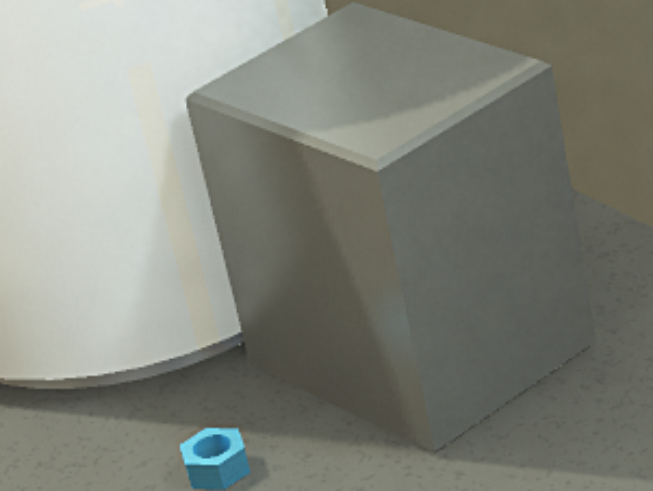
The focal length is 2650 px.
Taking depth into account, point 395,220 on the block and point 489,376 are 37mm apart.
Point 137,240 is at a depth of 430mm.
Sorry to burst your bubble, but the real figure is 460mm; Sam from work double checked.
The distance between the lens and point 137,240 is 460mm.
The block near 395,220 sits 420mm from the camera.
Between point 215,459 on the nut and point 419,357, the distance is 40mm.
